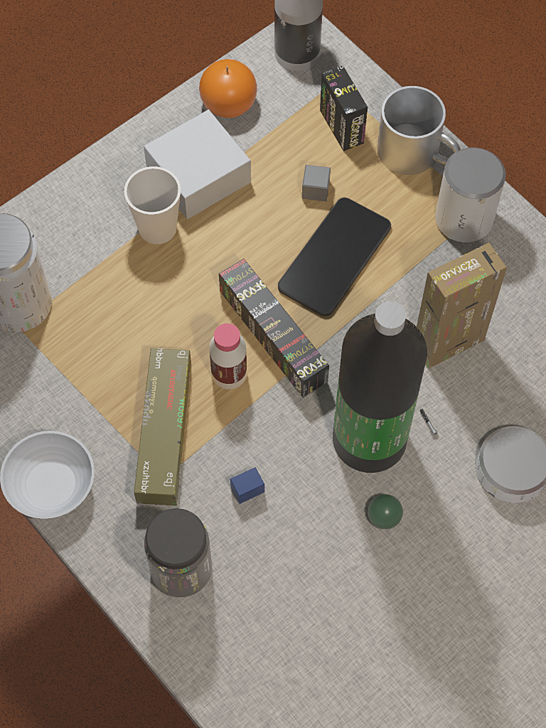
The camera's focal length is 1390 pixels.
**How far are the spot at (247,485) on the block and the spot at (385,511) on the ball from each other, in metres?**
0.16 meters

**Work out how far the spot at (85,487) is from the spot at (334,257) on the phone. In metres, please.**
0.43 meters

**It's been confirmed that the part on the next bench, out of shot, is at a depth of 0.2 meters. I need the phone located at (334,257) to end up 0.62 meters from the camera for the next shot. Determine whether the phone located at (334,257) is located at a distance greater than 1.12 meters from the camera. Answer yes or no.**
yes

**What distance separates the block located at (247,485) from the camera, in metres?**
1.58 meters

